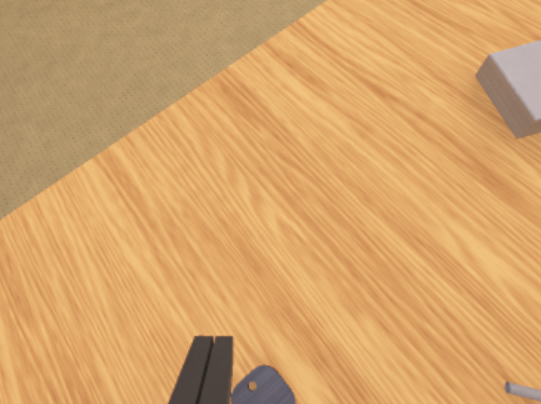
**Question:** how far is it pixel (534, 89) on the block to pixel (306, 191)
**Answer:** 13.1 cm or so.

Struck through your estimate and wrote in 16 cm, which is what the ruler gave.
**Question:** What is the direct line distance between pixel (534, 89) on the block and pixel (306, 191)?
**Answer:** I get 16 cm.

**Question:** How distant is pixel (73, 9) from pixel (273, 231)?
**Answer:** It comes to 193.1 cm.

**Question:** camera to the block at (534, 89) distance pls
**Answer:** Depth: 22.5 cm.

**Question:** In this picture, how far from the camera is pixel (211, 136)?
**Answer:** The camera is 25.9 cm from pixel (211, 136).

